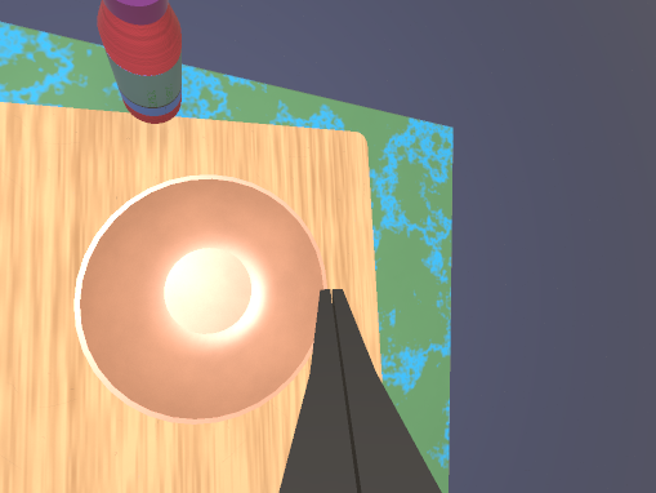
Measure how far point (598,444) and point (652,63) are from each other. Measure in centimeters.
165.3cm.

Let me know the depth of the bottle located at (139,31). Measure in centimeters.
16.5cm.

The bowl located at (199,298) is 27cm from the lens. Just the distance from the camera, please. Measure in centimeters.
27cm.

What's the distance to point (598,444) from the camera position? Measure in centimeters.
143.8cm.

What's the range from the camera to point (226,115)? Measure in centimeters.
29.1cm.

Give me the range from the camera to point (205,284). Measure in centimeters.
27.2cm.

